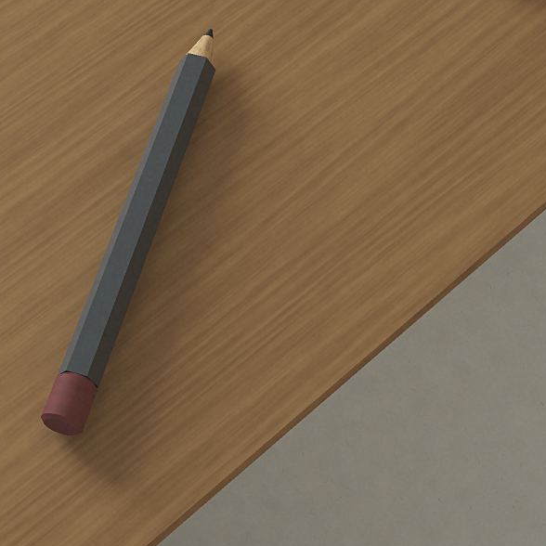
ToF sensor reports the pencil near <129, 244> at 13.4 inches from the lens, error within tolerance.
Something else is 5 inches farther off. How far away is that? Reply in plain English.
That comes to 18.4 inches.
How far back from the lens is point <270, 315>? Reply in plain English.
Point <270, 315> has a depth from the camera of 13.5 inches.
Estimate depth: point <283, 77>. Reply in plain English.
Point <283, 77> is at a depth of 15 inches.
